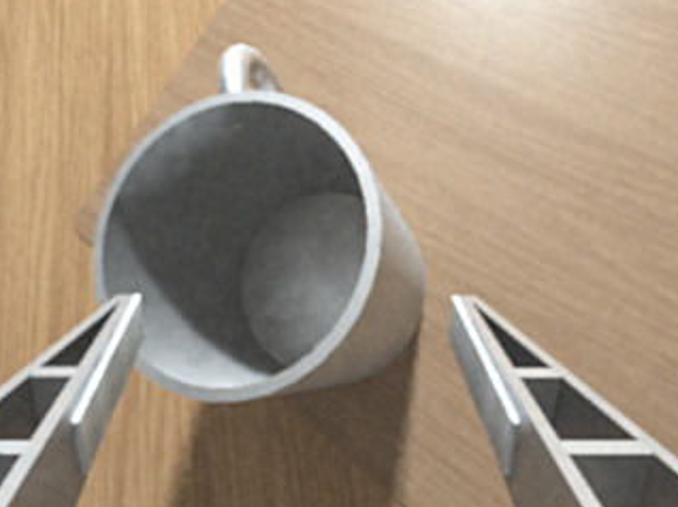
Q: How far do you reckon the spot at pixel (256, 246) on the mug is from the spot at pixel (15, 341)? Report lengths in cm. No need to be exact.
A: 13 centimeters
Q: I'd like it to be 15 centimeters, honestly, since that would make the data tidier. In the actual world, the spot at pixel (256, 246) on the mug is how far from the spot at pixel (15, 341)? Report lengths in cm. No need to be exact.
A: 13 centimeters
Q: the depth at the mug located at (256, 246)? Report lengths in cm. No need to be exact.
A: 24 centimeters
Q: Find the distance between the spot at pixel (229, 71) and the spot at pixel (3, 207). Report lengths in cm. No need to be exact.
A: 19 centimeters
